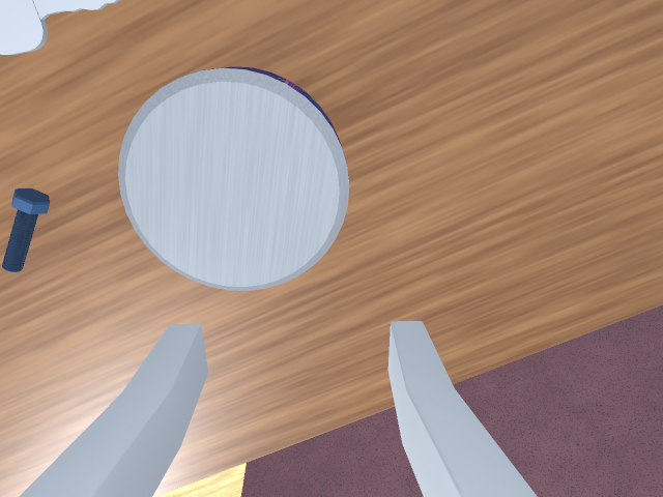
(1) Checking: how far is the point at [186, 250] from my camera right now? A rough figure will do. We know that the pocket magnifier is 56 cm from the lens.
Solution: Around 17 cm.
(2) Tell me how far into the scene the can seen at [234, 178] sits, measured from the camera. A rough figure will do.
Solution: Around 16 cm.
